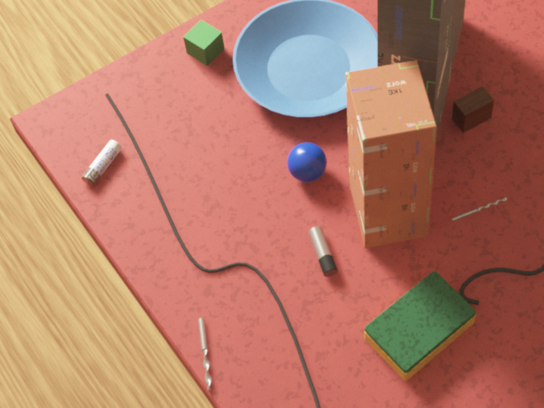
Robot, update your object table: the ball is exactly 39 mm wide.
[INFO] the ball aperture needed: 39 mm
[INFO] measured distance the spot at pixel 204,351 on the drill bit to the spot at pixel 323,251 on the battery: 145 mm
